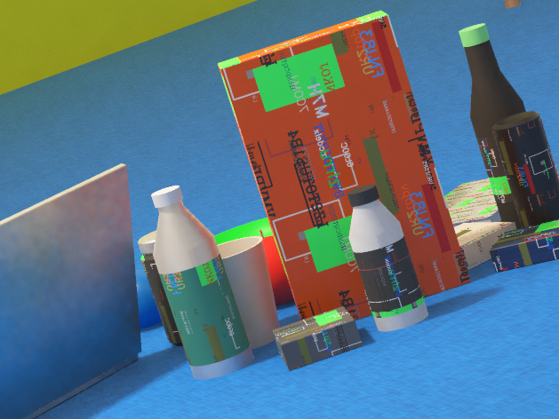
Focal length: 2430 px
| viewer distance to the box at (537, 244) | 2.49 m. |
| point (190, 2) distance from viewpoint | 5.96 m. |
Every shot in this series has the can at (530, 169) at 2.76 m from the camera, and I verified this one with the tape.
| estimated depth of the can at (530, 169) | 2.76 m. |
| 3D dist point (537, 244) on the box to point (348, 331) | 0.25 m. |
